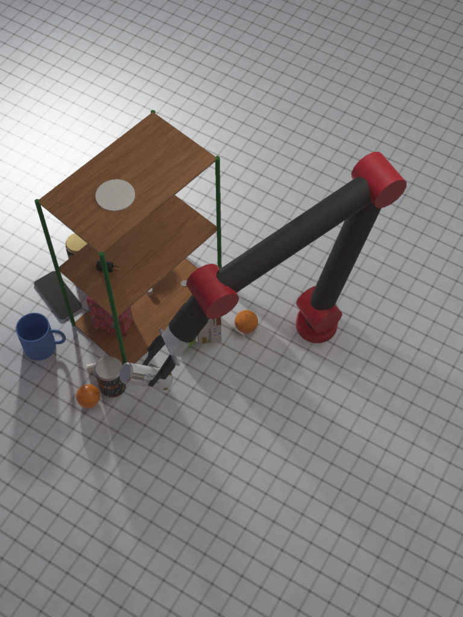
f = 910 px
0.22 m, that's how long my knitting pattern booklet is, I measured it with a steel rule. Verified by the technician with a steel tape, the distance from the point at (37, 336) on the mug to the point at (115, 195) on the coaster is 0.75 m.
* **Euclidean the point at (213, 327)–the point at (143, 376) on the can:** 0.38 m
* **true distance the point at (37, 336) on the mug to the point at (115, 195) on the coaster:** 0.75 m
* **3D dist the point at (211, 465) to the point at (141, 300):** 0.64 m
